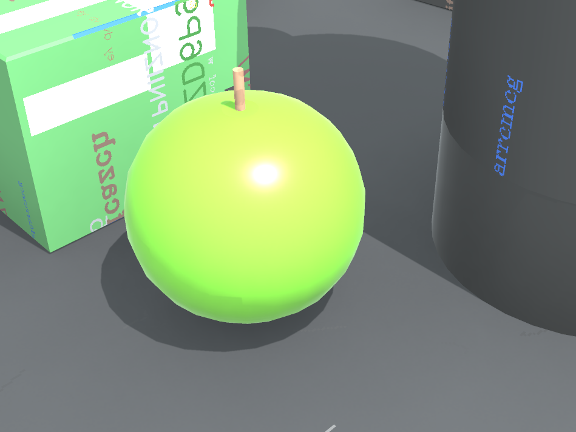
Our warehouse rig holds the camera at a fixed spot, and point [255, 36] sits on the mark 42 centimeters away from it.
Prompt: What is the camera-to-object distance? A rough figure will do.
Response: 42 centimeters

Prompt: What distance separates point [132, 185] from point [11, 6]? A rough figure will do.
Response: 8 centimeters

